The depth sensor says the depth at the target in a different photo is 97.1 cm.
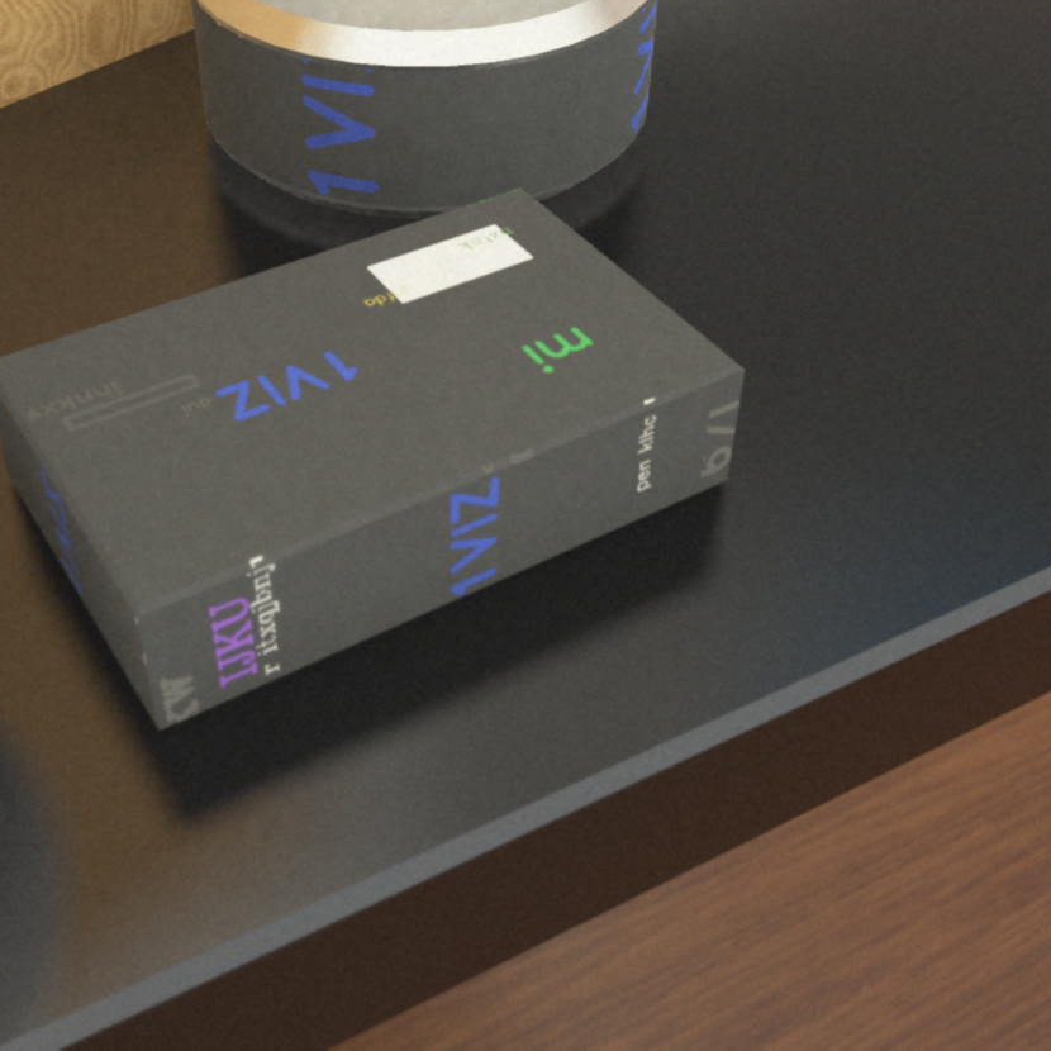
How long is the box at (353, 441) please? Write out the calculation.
Distance from the camera ~ 20.5 cm
Endpoints: (56, 553), (649, 291)
Span in the image = sqrt((649 - 56)**2 + (553 - 291)**2) = 648 px
Focal length ~ 1530 px
Real span = distance from the camera * span in the image / focal length = 20.5 * 648 / 1530 = 8.7 cm
